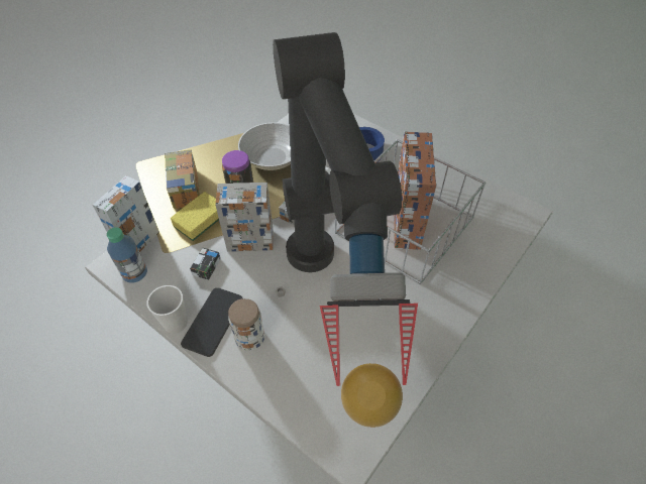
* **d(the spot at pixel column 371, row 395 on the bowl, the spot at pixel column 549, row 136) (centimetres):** 217.2
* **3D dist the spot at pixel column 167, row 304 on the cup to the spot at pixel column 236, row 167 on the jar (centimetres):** 35.7
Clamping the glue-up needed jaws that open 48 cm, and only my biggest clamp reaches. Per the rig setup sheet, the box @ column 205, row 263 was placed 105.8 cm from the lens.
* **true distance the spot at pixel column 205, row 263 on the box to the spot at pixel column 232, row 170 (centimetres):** 22.3
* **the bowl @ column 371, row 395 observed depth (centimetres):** 64.6
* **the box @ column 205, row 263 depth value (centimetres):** 105.8
